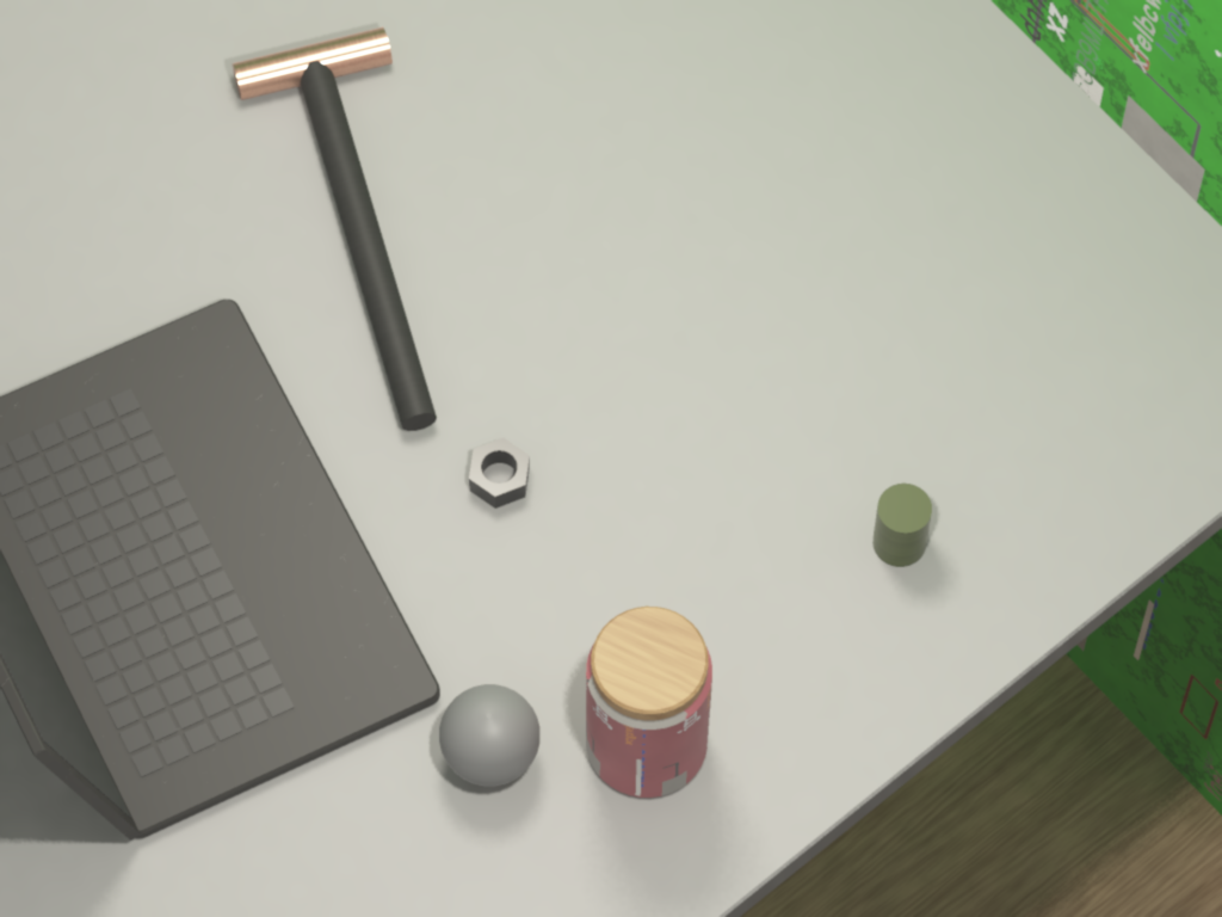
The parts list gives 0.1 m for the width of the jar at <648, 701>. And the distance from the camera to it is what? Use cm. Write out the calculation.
Real size = 10.0 cm, as given
Opposite edges: (586, 702), (710, 702)
Size in pixels = 710 - 586 = 124 px
Focal length ≈ 4650 px
Depth = focal length · real size / size in pixels = 4650 · 10.0 / 124 = 375.0 cm
